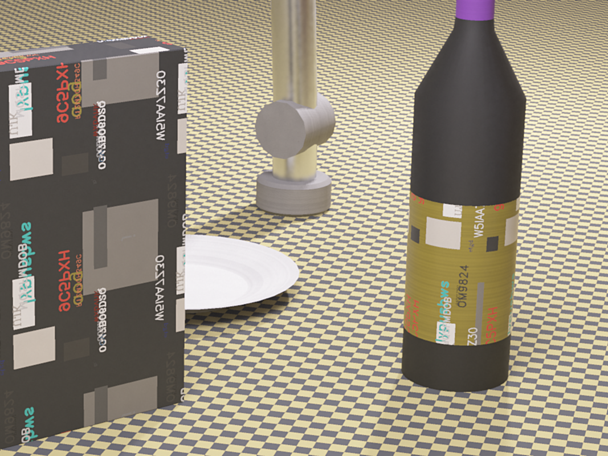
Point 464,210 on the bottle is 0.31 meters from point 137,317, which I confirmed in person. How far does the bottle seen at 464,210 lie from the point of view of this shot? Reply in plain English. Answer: The depth is 1.64 meters.
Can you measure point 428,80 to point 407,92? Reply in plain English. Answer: Straight line: 1.28 meters.
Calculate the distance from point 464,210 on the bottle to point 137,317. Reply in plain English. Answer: Straight line: 0.31 meters.
